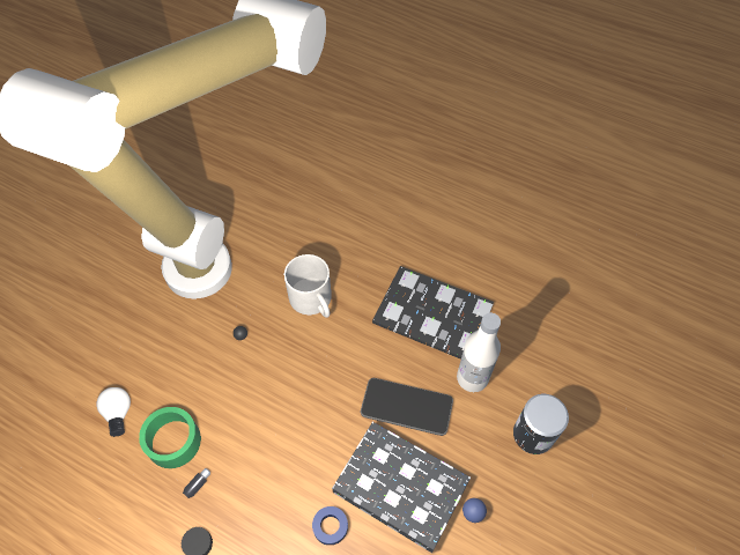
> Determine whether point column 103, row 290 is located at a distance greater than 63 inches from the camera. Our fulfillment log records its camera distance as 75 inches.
Yes
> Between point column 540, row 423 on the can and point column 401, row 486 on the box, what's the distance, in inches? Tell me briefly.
I get 14 inches.
